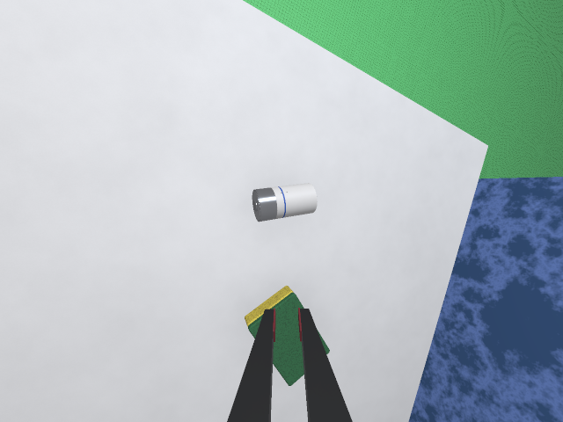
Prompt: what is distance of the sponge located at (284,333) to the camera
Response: 25.2 cm, roughly.

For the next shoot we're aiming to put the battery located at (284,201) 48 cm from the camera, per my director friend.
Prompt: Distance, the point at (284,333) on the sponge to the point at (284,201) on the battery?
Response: About 14.3 cm.

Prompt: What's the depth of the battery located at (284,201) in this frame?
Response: About 22.9 cm.

